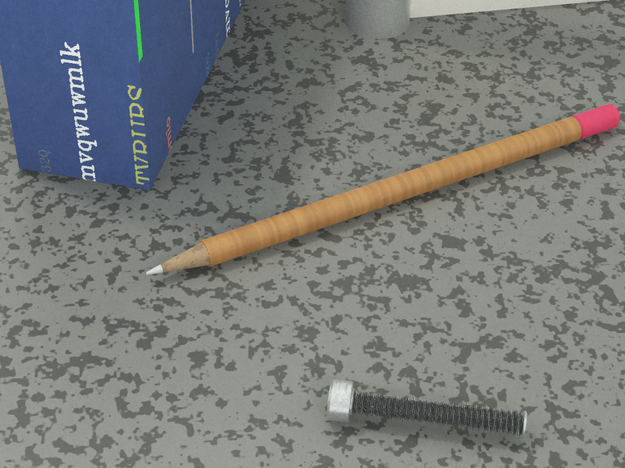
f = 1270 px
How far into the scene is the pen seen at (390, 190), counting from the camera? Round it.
34 cm
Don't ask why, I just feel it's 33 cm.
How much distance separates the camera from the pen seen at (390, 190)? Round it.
34 cm
